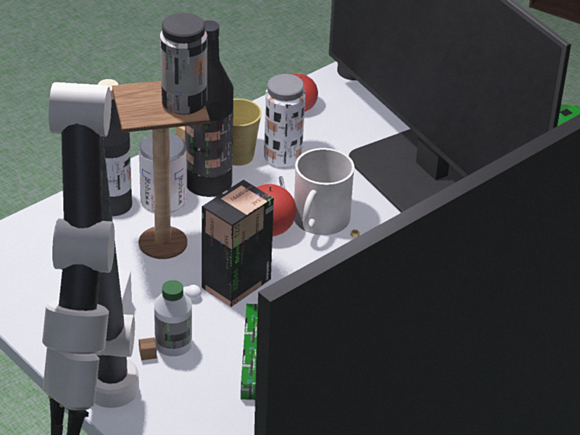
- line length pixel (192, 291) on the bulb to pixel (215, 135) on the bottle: 0.9ft
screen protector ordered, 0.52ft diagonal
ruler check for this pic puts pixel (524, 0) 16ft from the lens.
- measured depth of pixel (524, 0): 16ft
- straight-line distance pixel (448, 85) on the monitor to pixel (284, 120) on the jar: 1ft
